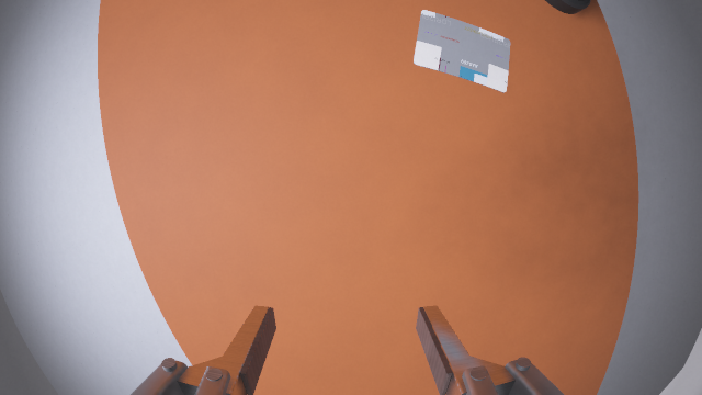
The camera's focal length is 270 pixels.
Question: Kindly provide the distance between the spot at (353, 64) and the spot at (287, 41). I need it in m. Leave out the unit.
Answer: 0.058

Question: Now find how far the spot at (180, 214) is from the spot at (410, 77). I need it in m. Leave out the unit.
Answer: 0.232

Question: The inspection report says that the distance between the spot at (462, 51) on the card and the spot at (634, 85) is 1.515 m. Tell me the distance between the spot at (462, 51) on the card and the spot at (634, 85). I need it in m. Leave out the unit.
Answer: 1.515

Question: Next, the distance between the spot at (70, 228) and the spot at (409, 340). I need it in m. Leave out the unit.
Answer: 1.653

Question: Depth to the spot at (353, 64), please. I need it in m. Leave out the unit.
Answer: 0.186

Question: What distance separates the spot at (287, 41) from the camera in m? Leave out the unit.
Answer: 0.183

